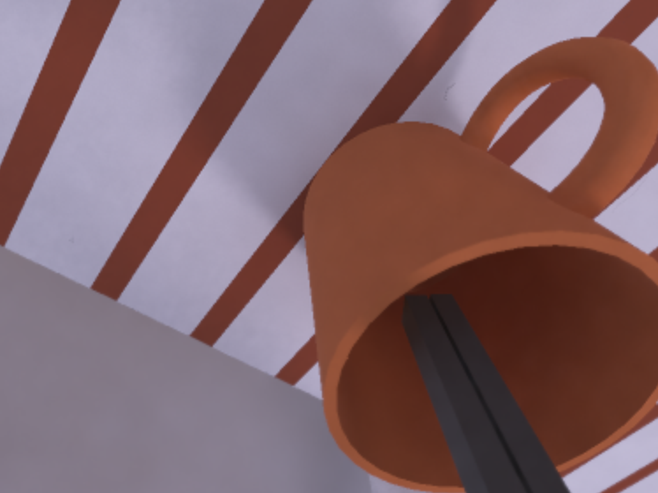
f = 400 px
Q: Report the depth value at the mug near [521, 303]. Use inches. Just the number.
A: 5.9
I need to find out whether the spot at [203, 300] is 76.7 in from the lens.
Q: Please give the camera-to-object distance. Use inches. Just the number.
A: 7.4
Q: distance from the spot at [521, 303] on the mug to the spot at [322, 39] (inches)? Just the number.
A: 4.6
